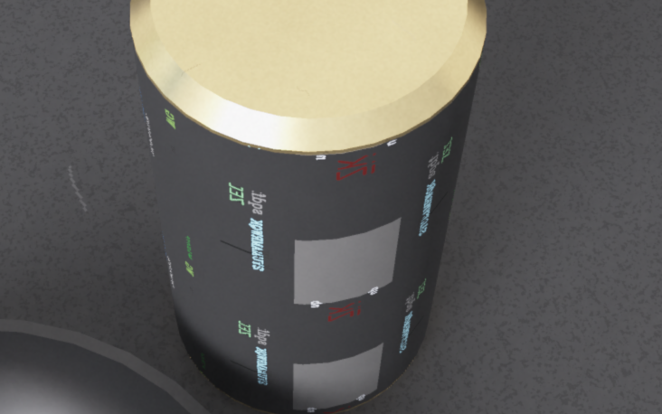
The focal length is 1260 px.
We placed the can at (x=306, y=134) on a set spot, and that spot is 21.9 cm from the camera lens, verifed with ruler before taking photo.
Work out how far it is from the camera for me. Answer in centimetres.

21.9 cm

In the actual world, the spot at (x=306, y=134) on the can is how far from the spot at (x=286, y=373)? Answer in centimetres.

9.4 cm

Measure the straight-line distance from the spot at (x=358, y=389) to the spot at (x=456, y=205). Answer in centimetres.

7.2 cm

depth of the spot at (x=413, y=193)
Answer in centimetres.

24.4 cm

